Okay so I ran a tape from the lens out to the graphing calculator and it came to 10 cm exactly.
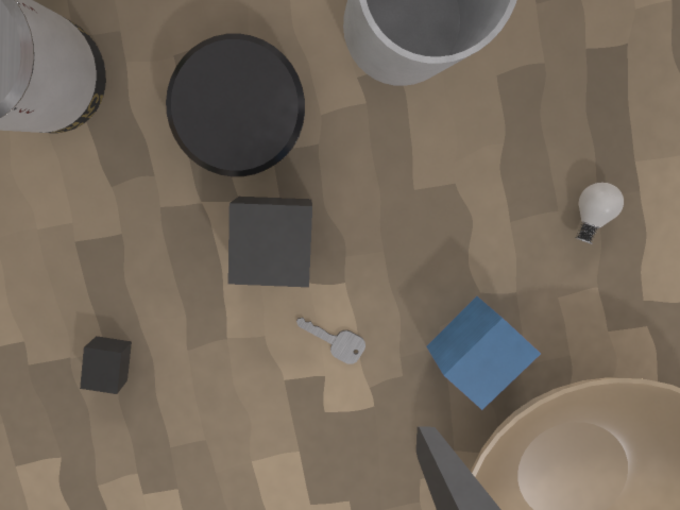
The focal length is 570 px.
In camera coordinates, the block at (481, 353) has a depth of 36 cm.
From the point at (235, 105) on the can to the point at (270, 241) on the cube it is 8 cm.
